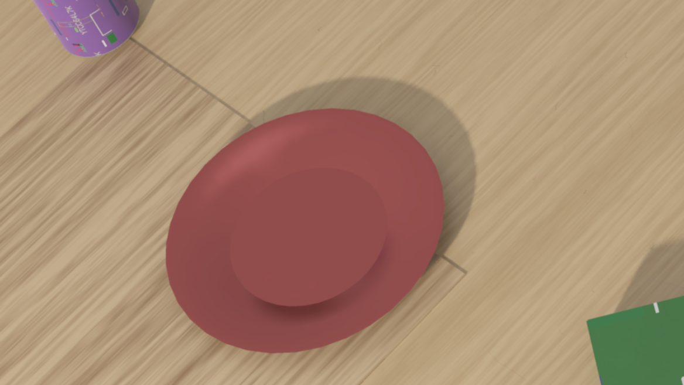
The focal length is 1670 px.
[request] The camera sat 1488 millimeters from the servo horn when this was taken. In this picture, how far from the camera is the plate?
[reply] 1133 millimeters
